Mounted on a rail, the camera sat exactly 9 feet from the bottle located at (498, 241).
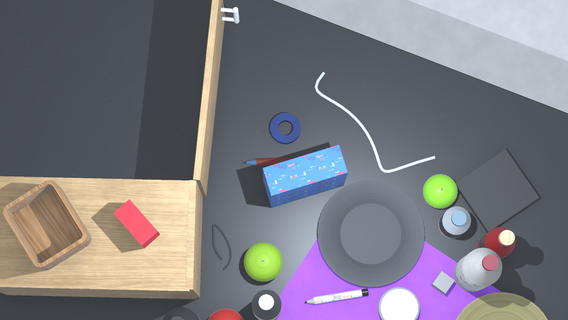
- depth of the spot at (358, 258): 10 feet.
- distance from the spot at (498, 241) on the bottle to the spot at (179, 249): 2 feet.
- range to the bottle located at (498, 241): 9 feet.
